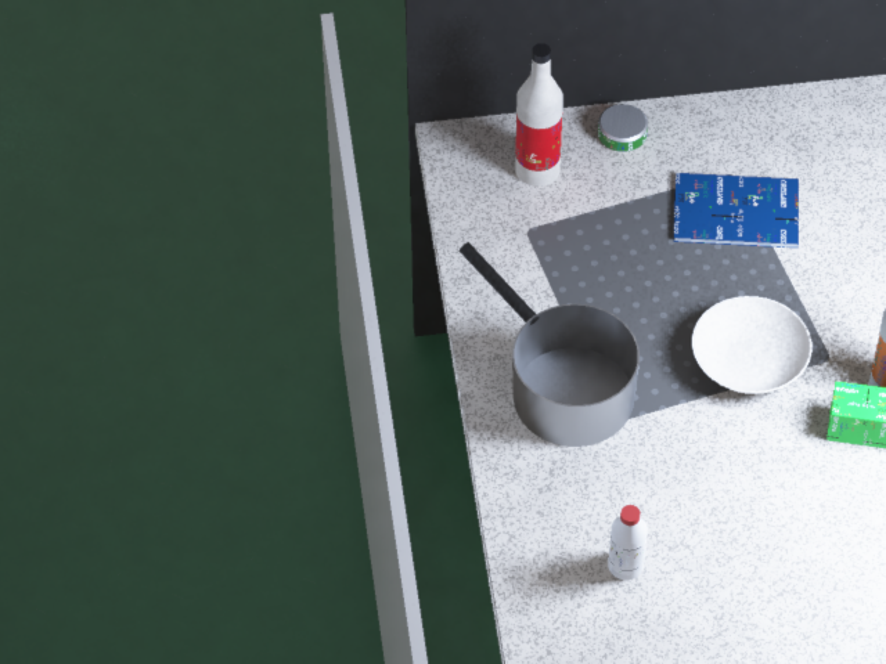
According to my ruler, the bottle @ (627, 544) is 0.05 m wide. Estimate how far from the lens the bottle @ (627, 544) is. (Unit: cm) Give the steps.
Physical span ≈ 5.0 cm (your figure)
Edge pixels: (611, 540), (645, 543)
Span in pixels = √((645 - 611)² + (543 - 540)²) = 34 px
Focal length ≈ 2820 px
Distance = focal length × physical span / span in pixels = 2820 × 5.0 / 34 = 414.7 cm
